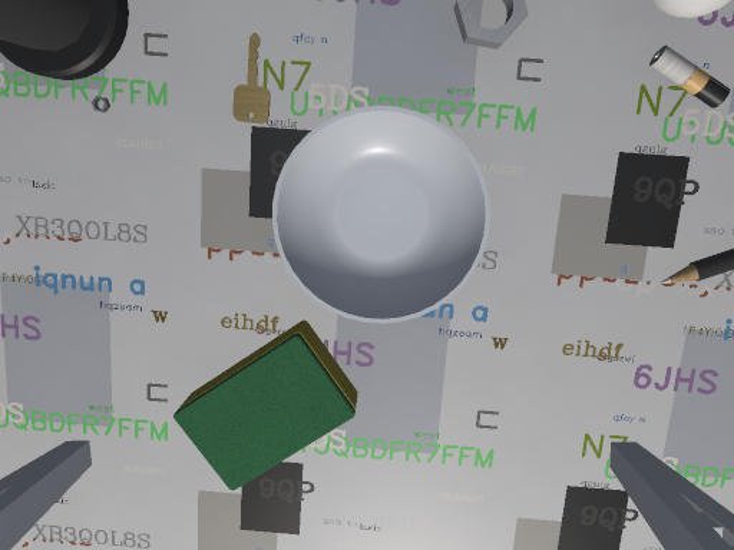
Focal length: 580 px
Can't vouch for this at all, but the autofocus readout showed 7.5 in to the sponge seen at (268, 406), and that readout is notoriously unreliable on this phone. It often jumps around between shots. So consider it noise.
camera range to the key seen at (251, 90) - 15.2 in
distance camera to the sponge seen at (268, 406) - 15.5 in
